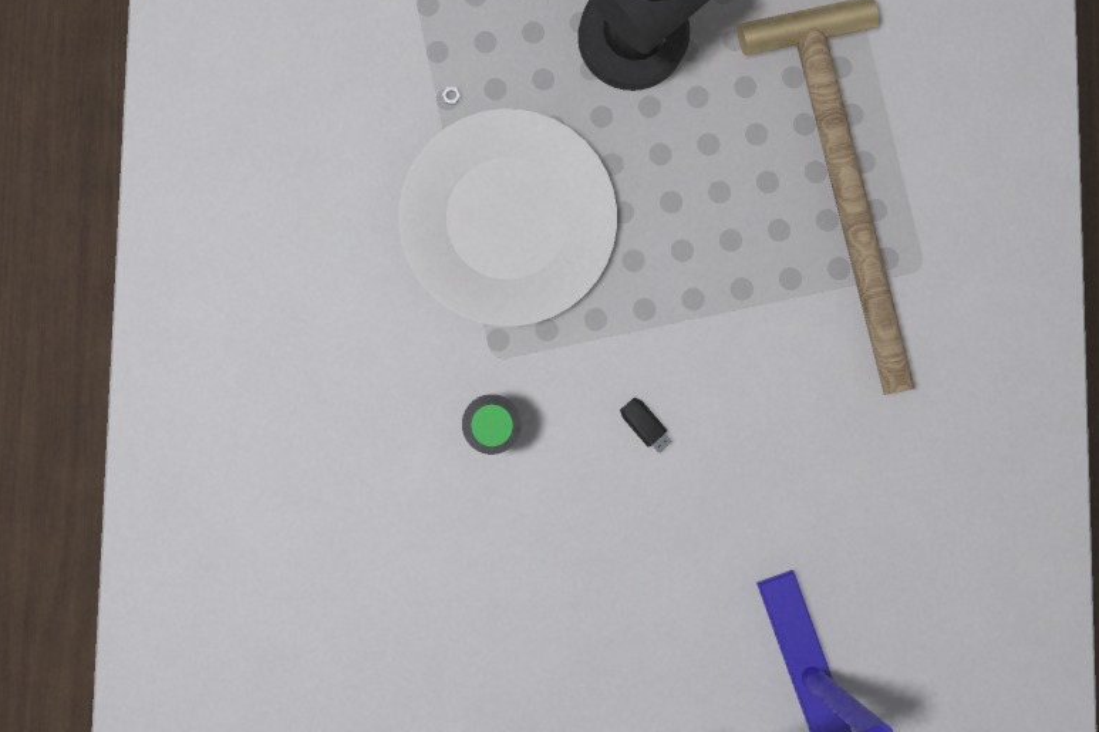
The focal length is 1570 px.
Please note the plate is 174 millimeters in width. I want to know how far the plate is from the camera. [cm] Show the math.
True size ≈ 17.4 cm (as stated)
Endpoints: (398, 217), (616, 217)
Size in pixels = 616 − 398 = 218 px
Distance from the camera = focal length × true size / size in pixels = 1570 × 17.4 / 218 = 125.3 cm
